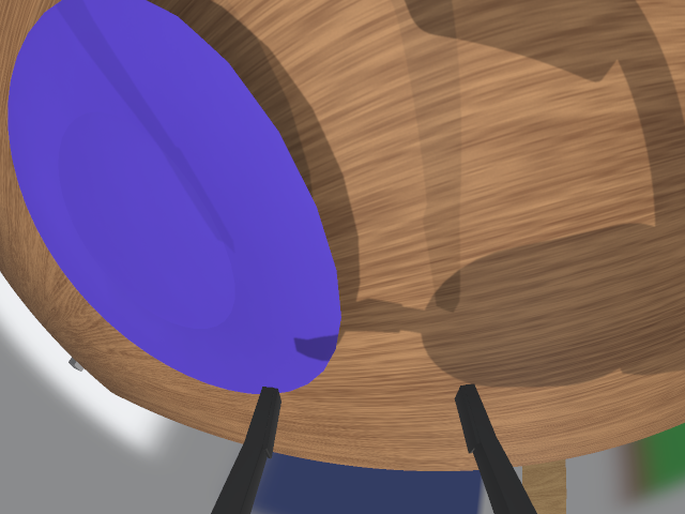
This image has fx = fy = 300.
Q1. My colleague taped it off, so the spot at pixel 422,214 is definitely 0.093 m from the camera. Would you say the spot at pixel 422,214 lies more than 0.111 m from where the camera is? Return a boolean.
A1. false

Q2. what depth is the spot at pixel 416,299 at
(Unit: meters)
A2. 0.116

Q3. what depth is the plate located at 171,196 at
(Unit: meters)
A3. 0.111

